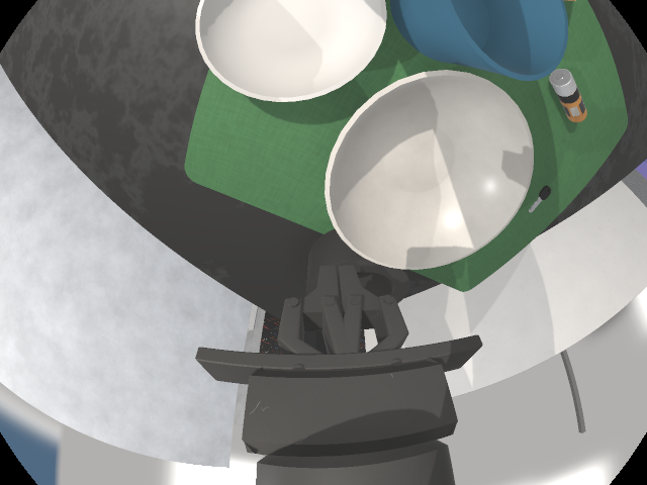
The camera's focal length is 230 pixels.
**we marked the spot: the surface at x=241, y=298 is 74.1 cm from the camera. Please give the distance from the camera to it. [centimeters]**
Based on your figure, 74.1 cm.

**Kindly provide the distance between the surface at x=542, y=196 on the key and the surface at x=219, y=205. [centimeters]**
It comes to 46.9 cm.

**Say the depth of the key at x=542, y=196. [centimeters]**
It's 23.9 cm away.

